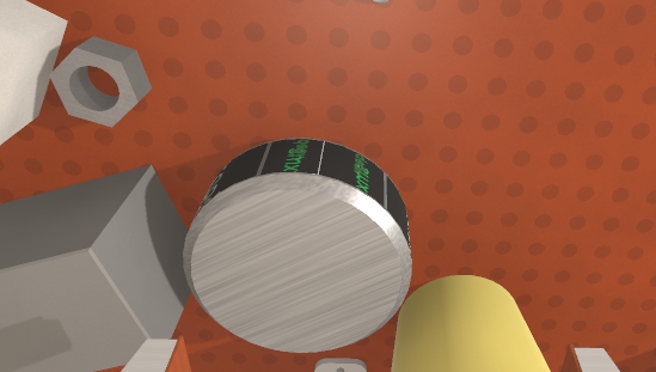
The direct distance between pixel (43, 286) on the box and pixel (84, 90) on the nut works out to 68 millimeters.
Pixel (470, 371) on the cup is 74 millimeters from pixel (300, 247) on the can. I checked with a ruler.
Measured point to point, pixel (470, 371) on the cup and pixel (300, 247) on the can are 74 millimeters apart.
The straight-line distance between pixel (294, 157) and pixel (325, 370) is 129 millimeters.
